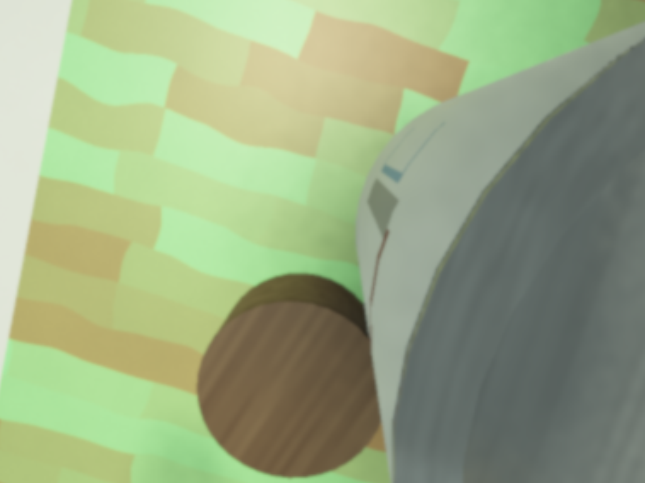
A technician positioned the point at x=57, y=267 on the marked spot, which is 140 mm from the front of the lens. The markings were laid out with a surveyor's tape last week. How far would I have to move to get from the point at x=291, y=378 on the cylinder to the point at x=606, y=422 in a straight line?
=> 88 mm
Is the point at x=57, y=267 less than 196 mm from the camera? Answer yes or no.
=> yes
